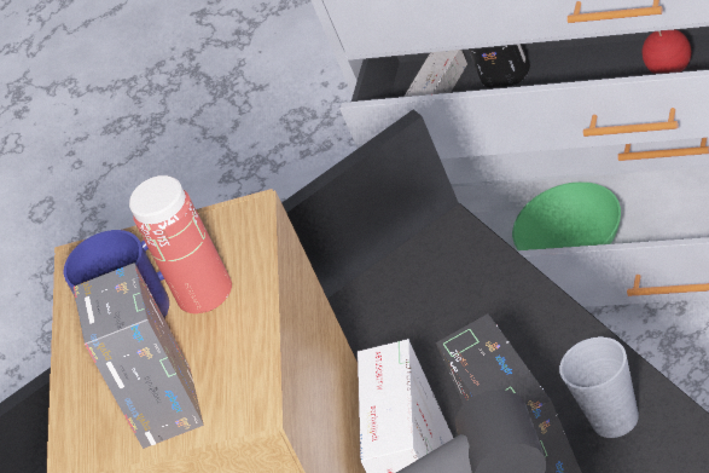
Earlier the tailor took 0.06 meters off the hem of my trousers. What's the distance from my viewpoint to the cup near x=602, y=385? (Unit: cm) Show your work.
Real size ≈ 6.7 cm
Opposite edges: (572, 394), (631, 381)
Apparent size = √((631 - 572)² + (394 - 381)²) = 60 px
Focal length ≈ 3320 px
Distance from the camera = focal length × real size / apparent size = 3320 × 6.7 / 60 = 370.7 cm
